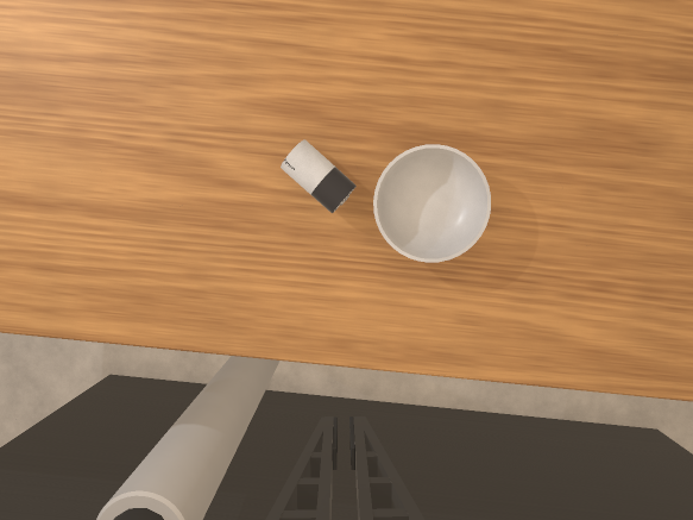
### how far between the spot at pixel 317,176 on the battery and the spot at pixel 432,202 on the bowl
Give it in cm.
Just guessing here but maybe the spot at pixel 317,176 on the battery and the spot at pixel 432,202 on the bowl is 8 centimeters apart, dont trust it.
10.8cm

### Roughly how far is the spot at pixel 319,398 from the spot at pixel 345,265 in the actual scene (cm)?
91.4cm

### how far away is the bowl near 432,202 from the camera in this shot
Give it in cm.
46cm

